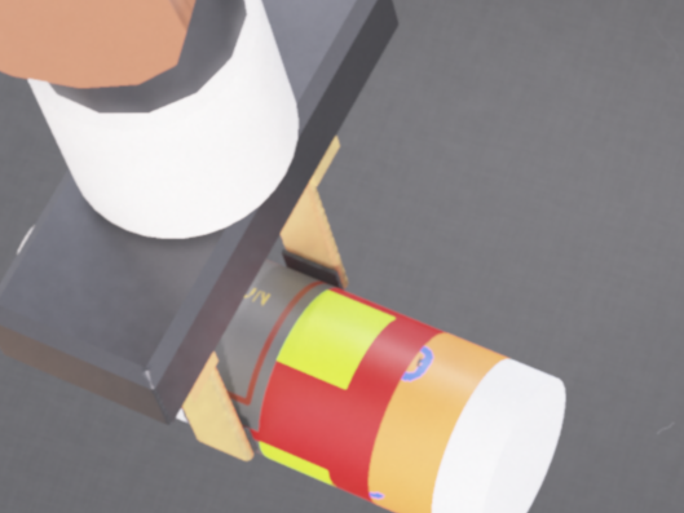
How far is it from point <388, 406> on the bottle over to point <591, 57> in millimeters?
Around 388 millimeters, point to point.
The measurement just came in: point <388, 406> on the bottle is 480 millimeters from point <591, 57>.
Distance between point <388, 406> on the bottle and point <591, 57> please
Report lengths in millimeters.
Straight line: 480 millimeters.
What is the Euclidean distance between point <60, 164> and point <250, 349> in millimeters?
Straight line: 431 millimeters.
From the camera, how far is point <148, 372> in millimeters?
It's 1114 millimeters away.
